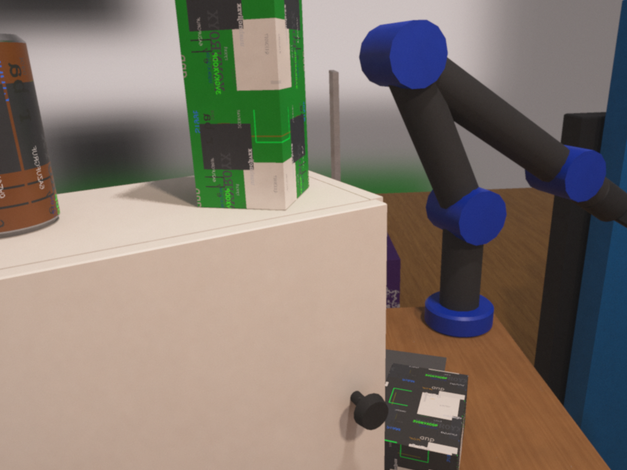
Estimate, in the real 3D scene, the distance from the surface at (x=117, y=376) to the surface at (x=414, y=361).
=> approximately 19.8 inches
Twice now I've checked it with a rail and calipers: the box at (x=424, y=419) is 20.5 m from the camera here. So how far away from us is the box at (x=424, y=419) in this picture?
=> About 20.5 inches, going by the photo. Is 20.5 m a typo?
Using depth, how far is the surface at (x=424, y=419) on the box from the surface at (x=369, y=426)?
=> approximately 5.9 inches
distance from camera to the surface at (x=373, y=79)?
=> approximately 27.4 inches
